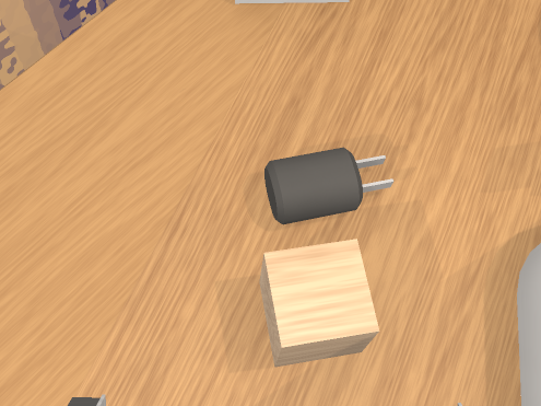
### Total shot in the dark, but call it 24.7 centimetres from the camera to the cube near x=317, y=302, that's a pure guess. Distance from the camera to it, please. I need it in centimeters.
27.5

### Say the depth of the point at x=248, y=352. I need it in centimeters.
30.5

